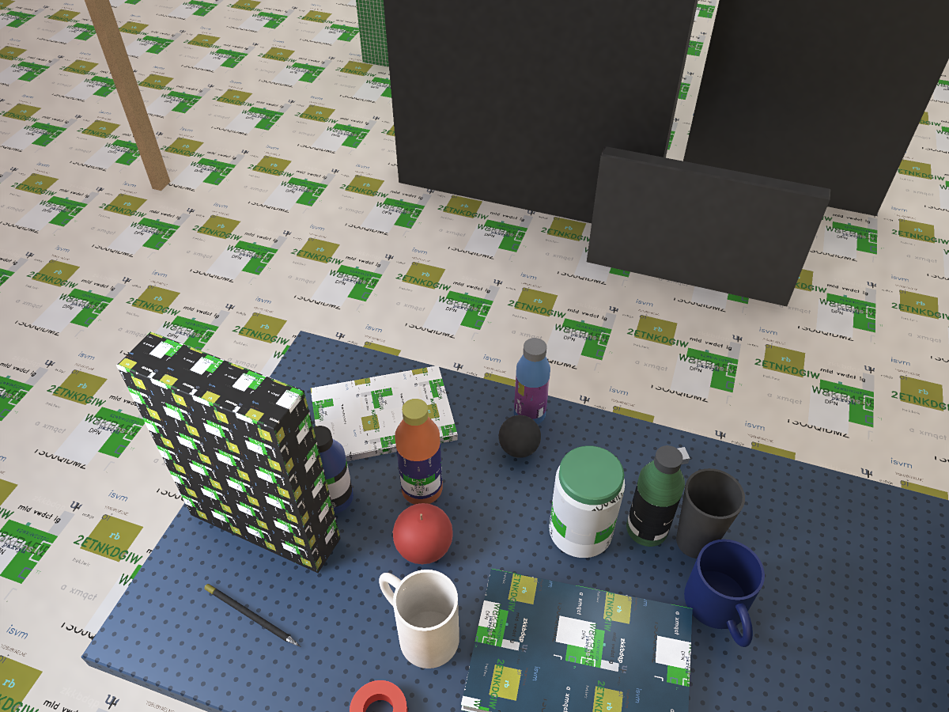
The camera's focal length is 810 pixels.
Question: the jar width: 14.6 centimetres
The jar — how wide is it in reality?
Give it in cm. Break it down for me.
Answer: Physical span ≈ 14.6 cm (given)
There's nothing to calculate: the width is 14.6 cm.
